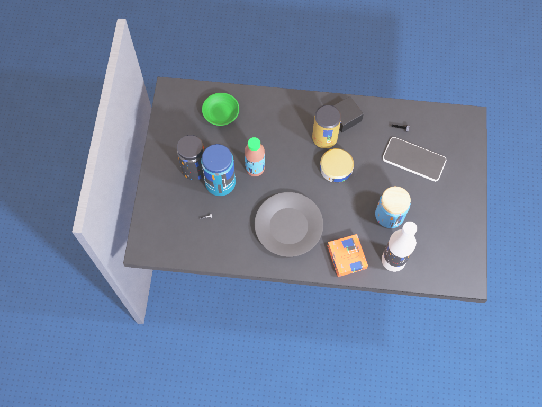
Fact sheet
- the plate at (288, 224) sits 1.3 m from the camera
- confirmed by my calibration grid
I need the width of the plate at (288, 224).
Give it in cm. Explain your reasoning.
Distance from the camera = 130.0 cm (as stated)
Endpoints: (254, 224), (323, 224)
Size in the image = 323 - 254 = 69 px
Focal length ≈ 760 px
Real size = distance from the camera × size in the image / focal length = 130.0 × 69 / 760 = 11.8 cm
